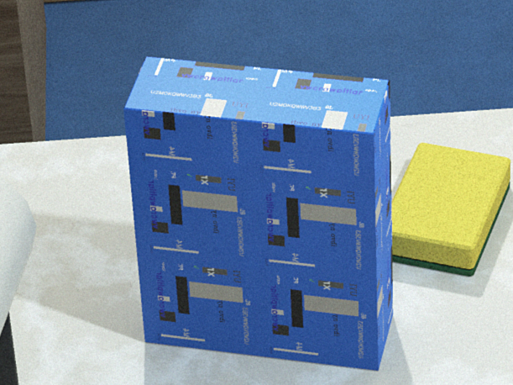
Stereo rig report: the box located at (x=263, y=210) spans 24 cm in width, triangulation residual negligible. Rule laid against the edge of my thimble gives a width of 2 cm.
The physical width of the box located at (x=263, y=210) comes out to 24 cm.
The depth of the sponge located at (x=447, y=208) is 251 cm.
